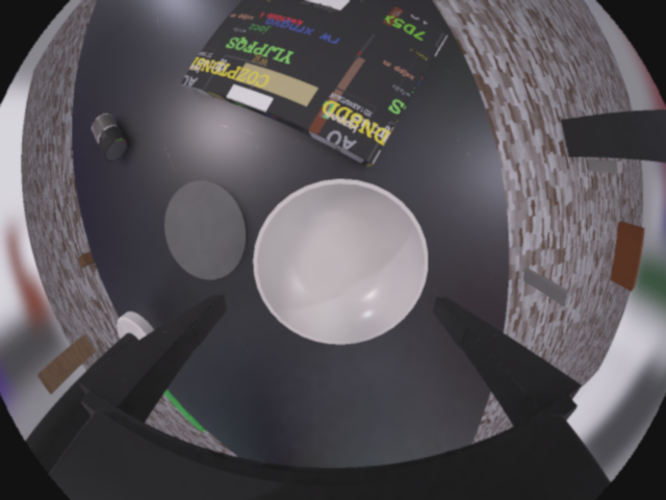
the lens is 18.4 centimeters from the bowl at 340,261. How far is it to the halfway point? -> 9.2 centimeters
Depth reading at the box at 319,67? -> roughly 12.6 centimeters
